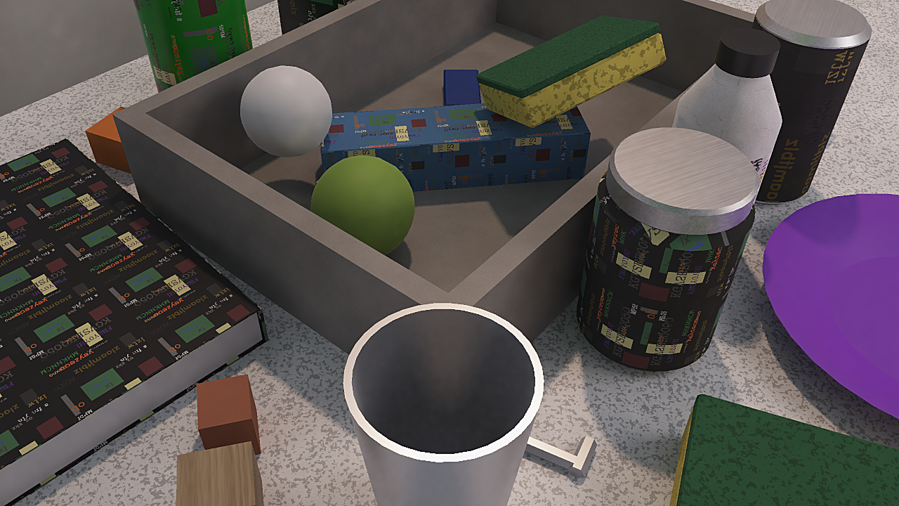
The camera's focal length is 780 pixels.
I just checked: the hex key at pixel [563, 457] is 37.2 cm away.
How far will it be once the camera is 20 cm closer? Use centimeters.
17.2

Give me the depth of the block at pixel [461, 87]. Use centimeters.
60.2

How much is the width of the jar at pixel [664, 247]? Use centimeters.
7.3

